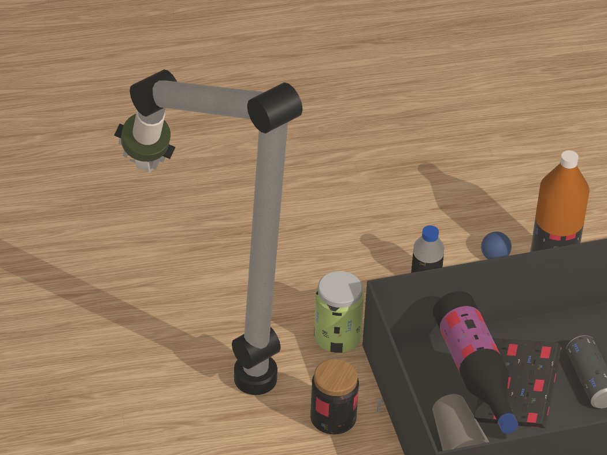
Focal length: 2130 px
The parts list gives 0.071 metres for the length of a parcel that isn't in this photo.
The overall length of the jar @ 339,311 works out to 0.15 metres.
